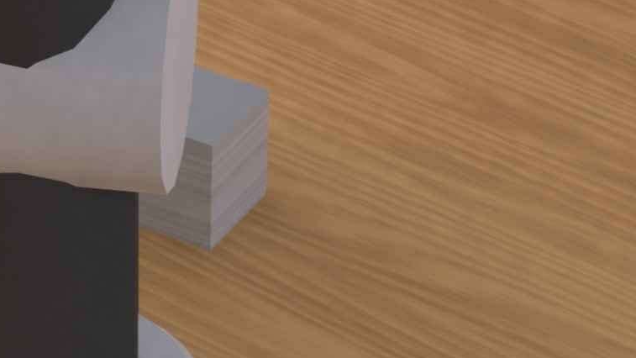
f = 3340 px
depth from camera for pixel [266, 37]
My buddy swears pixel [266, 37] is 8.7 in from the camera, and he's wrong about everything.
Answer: 47.2 in
